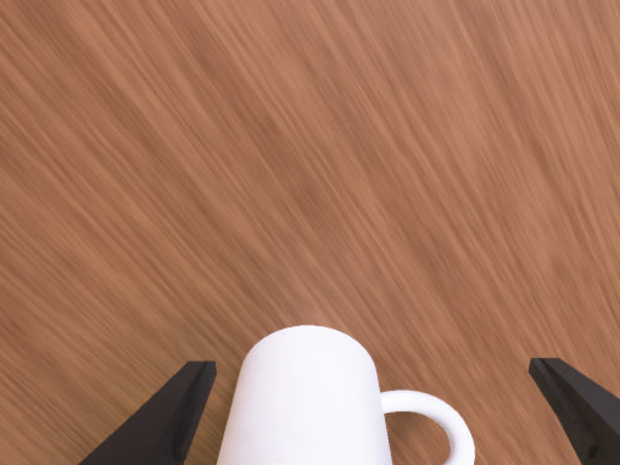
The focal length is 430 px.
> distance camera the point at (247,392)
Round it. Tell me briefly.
Somewhere near 19 cm.
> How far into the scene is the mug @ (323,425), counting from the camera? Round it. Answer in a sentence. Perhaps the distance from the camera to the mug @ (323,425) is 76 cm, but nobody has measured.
It's about 16 cm away.
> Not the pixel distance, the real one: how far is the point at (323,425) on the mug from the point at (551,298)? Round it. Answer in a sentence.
My estimate is 13 cm.
